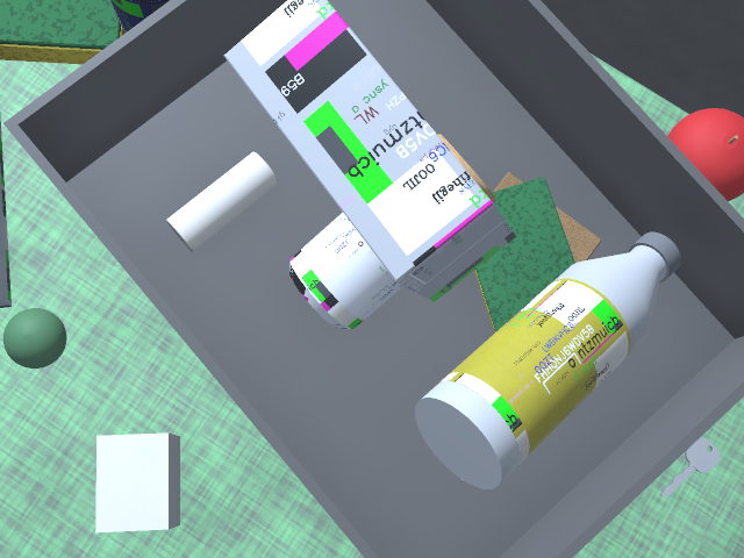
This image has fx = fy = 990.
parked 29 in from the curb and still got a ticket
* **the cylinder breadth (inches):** 1
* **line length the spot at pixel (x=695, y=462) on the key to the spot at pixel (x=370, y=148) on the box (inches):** 13
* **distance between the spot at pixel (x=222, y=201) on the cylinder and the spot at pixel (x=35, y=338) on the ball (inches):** 6
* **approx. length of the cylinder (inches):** 3
